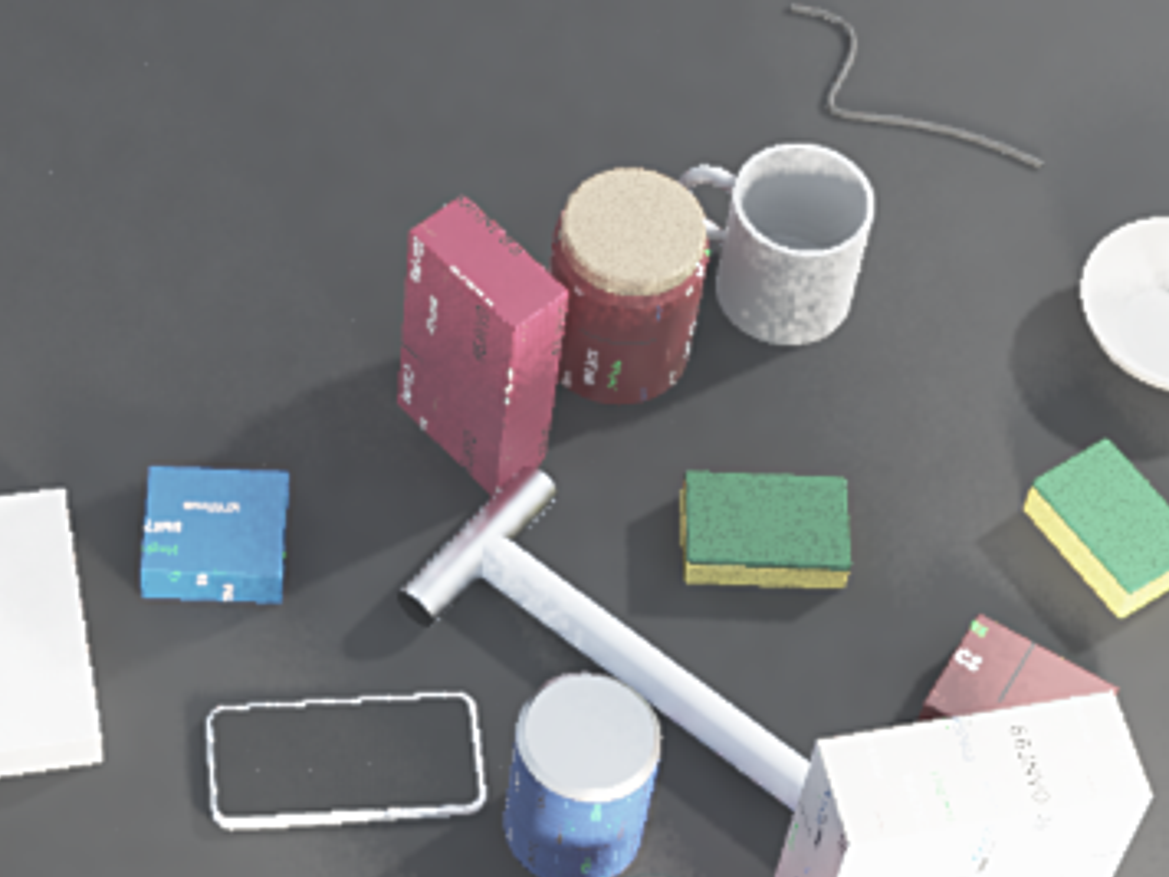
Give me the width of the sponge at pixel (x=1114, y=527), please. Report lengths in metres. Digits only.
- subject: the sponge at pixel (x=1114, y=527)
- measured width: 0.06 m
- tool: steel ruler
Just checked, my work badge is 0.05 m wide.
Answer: 0.06
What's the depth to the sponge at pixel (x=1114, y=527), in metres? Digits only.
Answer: 1.82
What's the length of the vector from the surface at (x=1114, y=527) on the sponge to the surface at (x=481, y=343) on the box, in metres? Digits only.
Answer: 0.37
